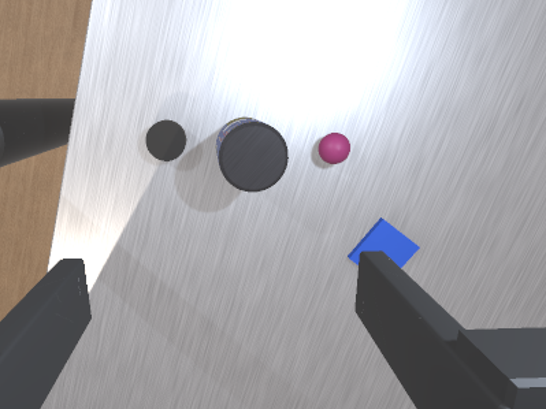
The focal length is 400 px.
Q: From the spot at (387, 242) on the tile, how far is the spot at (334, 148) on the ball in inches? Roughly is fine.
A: approximately 7 inches
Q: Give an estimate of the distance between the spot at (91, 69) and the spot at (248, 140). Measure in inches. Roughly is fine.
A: approximately 9 inches
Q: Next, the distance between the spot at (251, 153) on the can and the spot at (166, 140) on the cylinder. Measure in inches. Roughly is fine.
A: approximately 5 inches
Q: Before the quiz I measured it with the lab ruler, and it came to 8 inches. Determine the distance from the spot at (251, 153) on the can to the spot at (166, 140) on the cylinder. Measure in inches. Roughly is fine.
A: 8 inches
